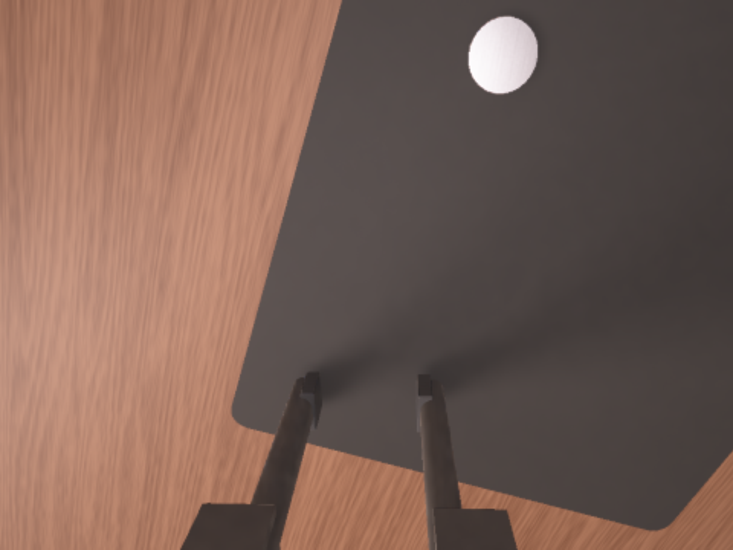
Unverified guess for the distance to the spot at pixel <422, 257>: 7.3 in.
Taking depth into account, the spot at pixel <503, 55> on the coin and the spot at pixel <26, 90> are 5.8 in apart.
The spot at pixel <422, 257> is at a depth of 6.2 in.
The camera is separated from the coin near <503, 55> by 5.1 in.
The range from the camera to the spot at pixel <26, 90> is 5.6 in.
